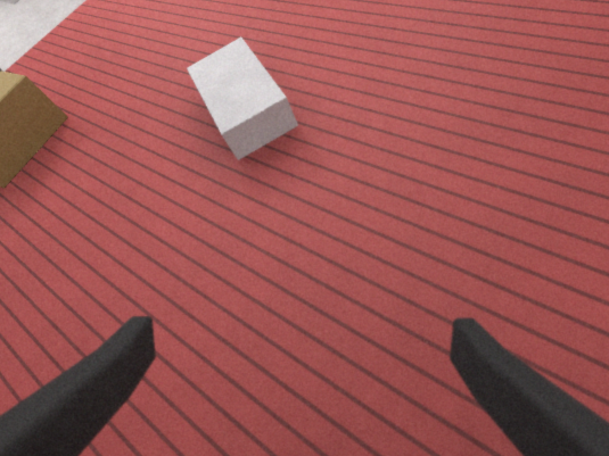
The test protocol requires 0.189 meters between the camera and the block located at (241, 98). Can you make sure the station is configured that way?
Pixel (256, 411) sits 0.169 meters from the camera.
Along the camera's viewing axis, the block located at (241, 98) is 0.238 meters out.
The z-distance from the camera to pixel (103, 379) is 0.112 meters.
